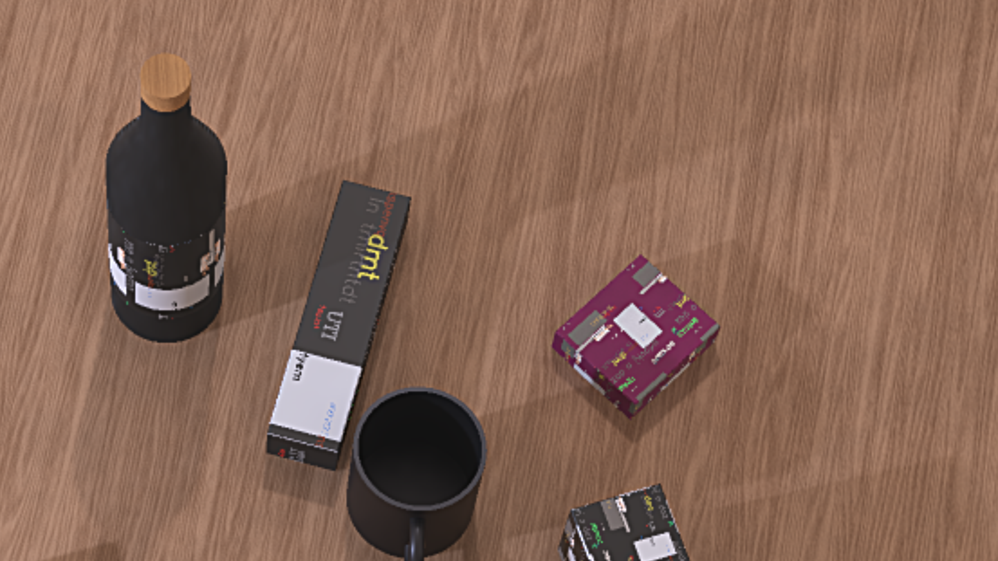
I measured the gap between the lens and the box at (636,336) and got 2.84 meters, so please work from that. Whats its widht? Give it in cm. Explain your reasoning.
Distance from the camera ≈ 284.0 cm, as given
Opposite edges: (590, 381), (680, 291)
Apparent size = √((680 - 590)² + (381 - 291)²) = 127 px
Focal length ≈ 3180 px
Real size = distance from the camera × apparent size / focal length = 284.0 × 127 / 3180 = 11.3 cm
